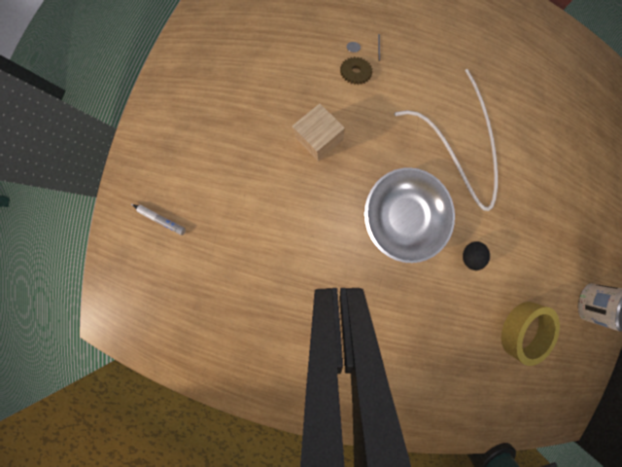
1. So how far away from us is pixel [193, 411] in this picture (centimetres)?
51.5 cm
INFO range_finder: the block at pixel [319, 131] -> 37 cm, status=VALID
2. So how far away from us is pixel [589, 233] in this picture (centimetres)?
38.5 cm
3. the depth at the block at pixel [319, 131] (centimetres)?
37 cm
